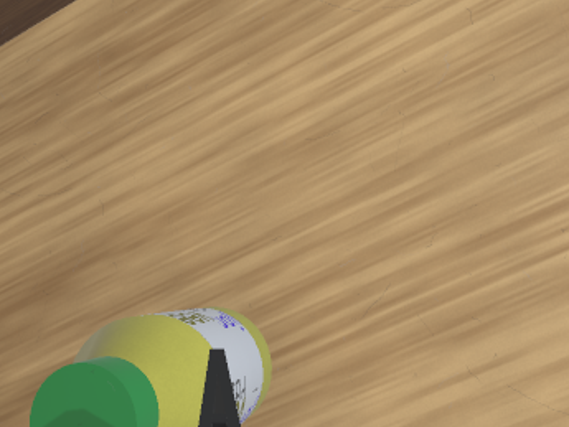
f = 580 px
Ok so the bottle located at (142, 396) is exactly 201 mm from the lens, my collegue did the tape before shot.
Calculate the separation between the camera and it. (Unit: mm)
The camera is 201 mm from the bottle located at (142, 396).
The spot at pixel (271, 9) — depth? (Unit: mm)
351 mm.
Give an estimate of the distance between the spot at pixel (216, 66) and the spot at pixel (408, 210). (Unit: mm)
It comes to 145 mm.
